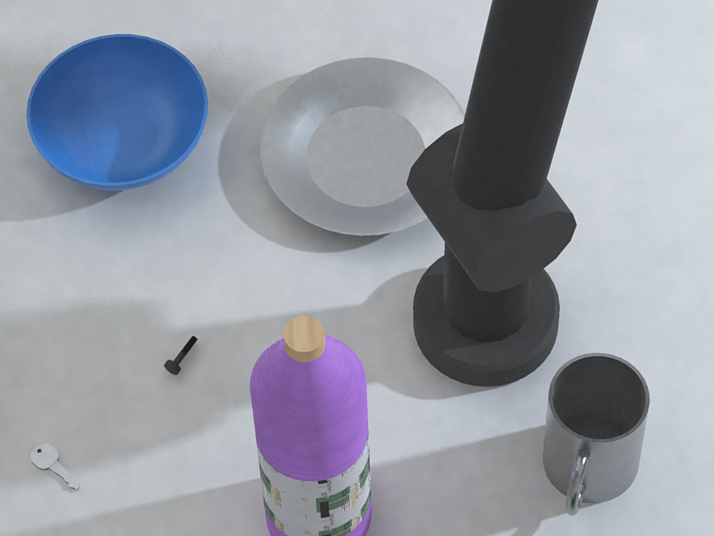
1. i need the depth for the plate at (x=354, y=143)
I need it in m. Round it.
Around 2.3m.
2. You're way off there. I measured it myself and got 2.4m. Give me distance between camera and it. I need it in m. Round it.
2.4m from the camera.
